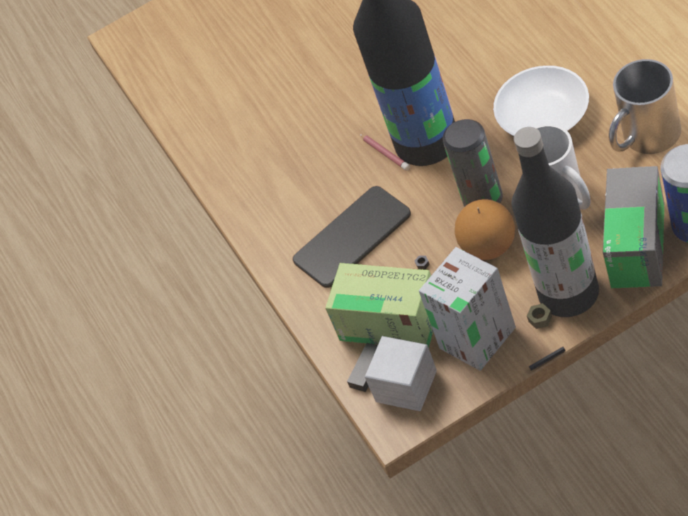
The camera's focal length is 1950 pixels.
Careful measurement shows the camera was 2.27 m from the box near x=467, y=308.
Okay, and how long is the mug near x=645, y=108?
0.12 m
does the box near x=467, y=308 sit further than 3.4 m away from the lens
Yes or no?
no
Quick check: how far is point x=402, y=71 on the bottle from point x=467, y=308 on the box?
0.34 m
